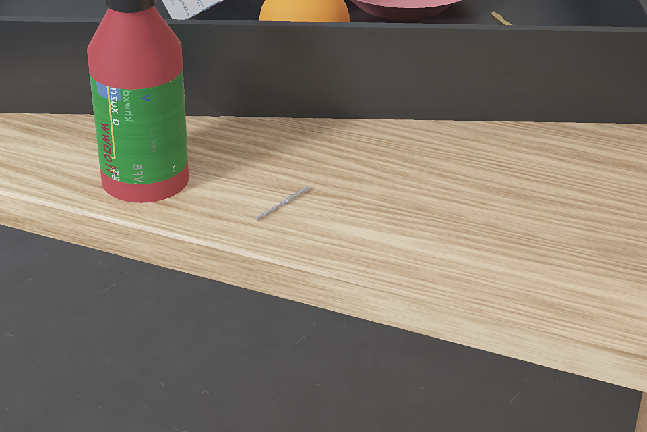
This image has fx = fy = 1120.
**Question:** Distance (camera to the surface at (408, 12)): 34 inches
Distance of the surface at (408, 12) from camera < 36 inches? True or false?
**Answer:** true

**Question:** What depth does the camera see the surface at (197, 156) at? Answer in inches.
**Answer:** Depth: 28.1 inches.

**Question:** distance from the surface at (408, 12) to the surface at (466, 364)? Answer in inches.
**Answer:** Straight line: 26.4 inches.

